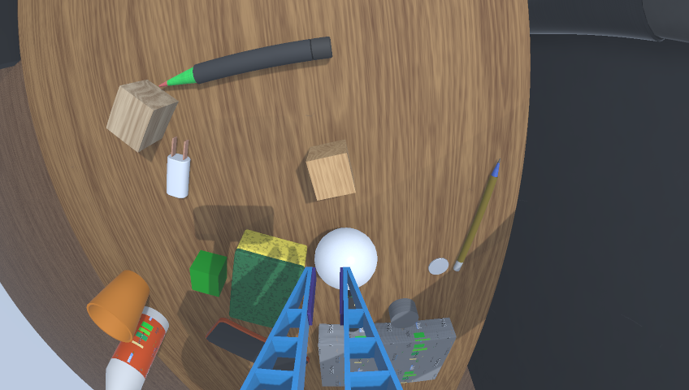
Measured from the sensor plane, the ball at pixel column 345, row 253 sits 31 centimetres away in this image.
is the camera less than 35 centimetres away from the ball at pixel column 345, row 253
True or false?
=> true
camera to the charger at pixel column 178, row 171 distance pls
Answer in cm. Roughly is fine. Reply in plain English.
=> It's 31 centimetres away.
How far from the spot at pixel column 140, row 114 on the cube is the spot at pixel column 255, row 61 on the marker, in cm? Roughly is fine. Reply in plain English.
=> It comes to 13 centimetres.
